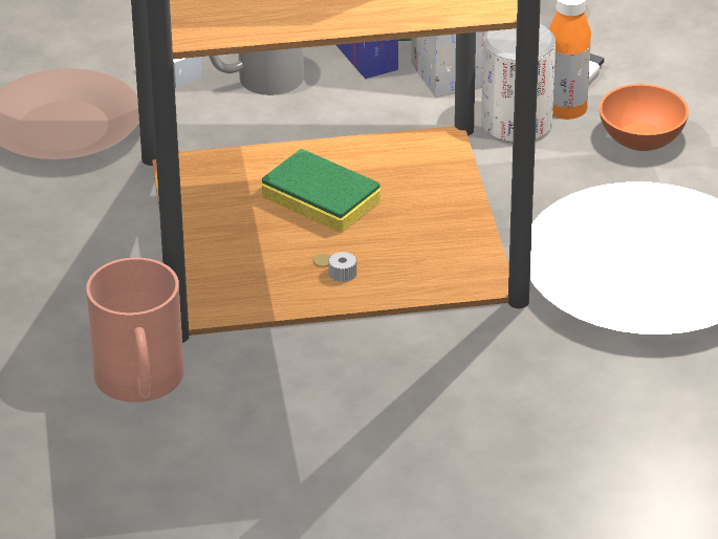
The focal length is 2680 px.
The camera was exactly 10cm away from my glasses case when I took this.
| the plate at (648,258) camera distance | 261cm. |
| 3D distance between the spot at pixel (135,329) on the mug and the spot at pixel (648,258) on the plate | 53cm. |
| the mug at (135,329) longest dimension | 14cm. |
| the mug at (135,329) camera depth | 239cm. |
